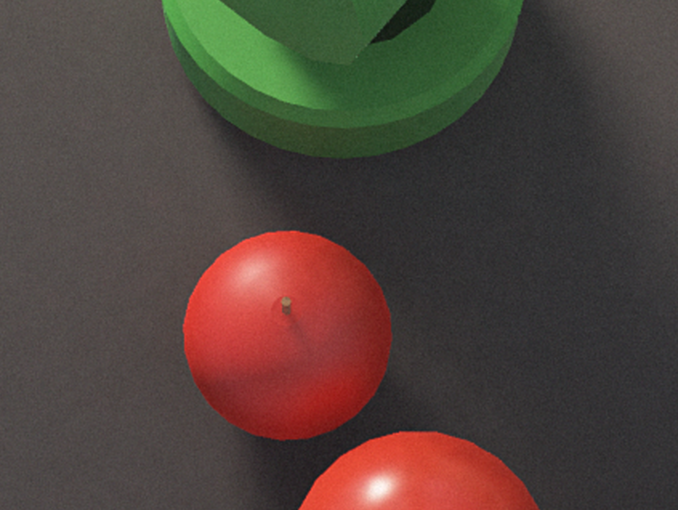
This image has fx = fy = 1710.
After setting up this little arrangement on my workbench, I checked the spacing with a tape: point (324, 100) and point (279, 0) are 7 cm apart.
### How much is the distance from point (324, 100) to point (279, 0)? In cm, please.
I'll go with the given 7 cm.

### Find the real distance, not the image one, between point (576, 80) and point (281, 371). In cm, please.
17 cm

